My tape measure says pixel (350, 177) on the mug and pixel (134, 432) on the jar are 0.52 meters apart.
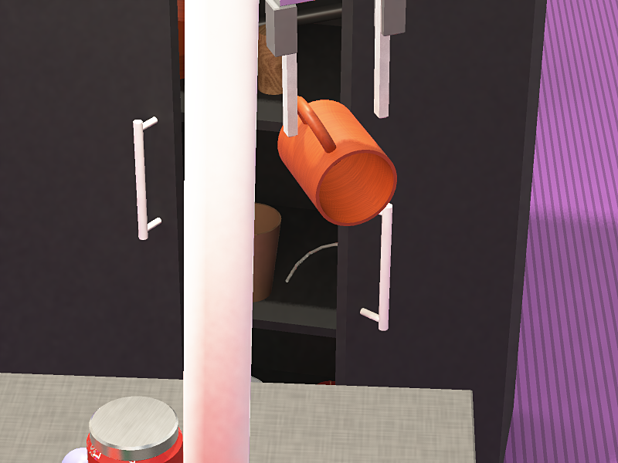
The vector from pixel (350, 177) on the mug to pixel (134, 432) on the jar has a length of 0.52 meters.
